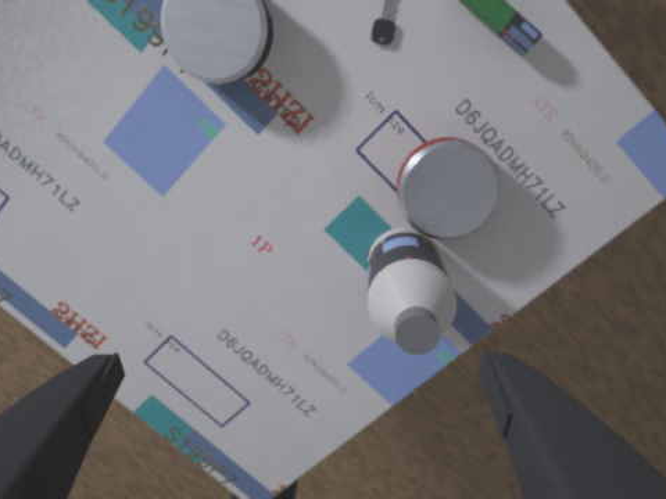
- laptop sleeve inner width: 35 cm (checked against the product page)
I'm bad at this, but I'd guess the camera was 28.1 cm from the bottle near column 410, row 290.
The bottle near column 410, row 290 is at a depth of 34.1 cm.
